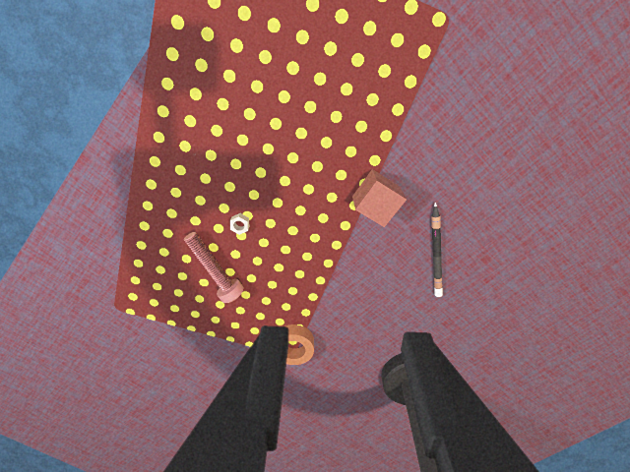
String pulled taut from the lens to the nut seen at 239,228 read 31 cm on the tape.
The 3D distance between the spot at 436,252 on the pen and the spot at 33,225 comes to 103 cm.
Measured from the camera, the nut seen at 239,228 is 31 cm away.
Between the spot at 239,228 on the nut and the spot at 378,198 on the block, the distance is 12 cm.
